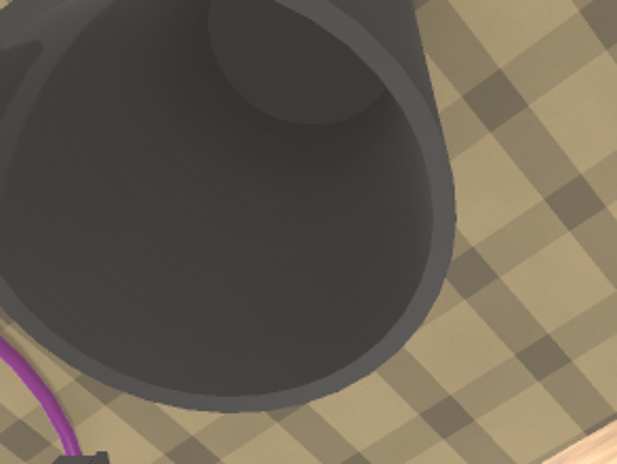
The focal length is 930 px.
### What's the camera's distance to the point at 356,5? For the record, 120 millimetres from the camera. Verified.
I'll go with the given 120 millimetres.

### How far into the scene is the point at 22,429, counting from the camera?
265 millimetres from the camera.

